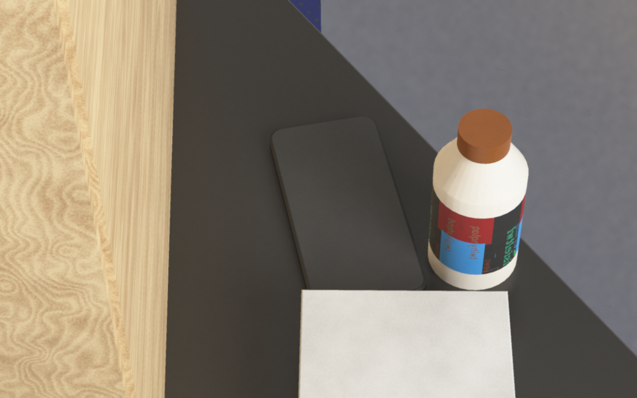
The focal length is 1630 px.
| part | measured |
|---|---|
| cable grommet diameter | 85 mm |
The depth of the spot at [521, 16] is 1429 mm.
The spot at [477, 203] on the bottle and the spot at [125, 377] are 251 mm apart.
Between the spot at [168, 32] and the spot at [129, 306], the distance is 339 mm.
